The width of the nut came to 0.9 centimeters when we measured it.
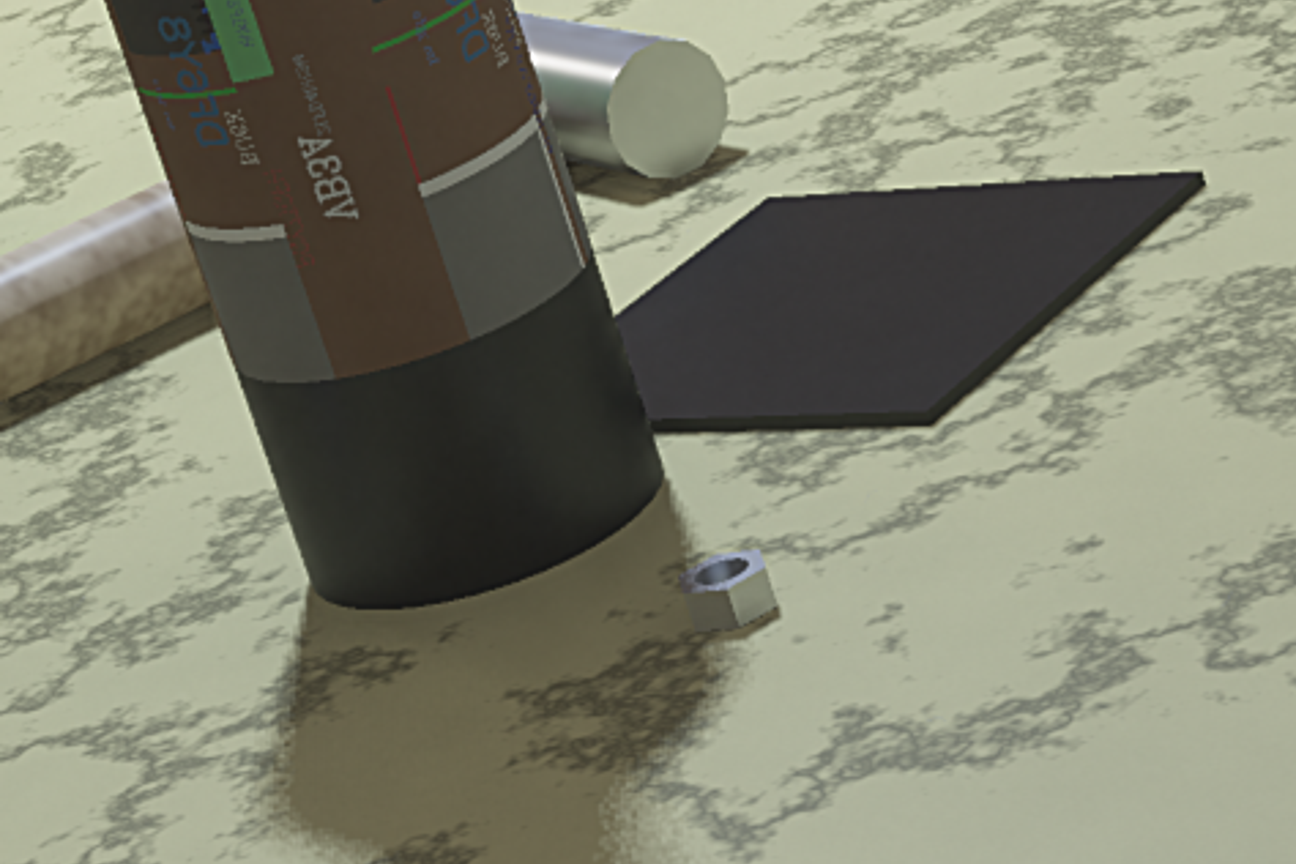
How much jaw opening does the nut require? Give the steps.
Actual size = 0.9 cm (given)
So the width is 0.9 cm.
